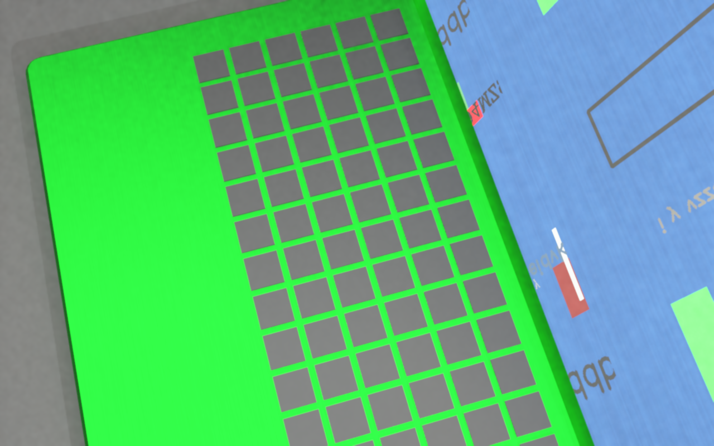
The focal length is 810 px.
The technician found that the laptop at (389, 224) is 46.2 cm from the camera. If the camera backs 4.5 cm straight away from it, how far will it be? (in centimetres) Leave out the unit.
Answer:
50.7
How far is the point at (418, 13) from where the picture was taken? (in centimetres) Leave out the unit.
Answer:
51.6
